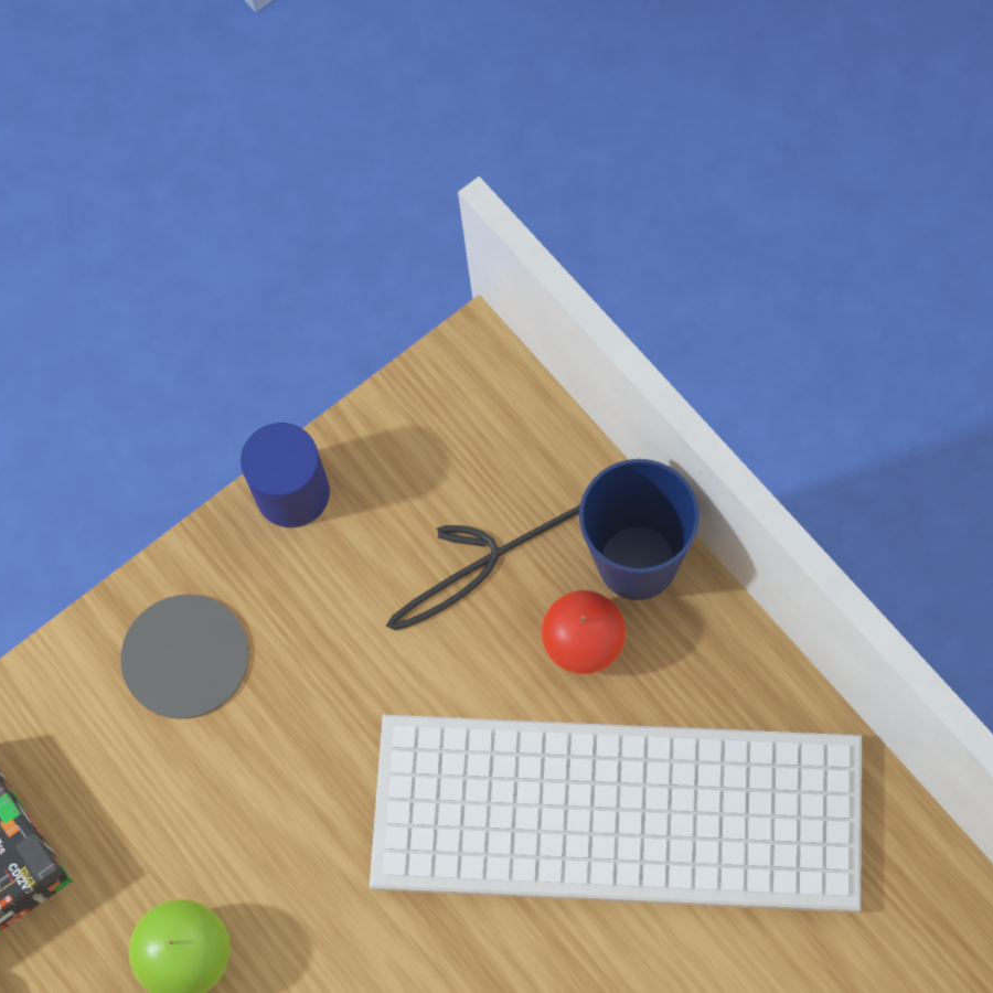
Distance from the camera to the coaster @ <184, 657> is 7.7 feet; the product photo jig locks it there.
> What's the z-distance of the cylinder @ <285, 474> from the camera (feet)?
7.6 feet
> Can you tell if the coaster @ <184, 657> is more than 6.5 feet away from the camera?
yes
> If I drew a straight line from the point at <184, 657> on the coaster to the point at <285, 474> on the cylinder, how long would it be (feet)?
0.7 feet
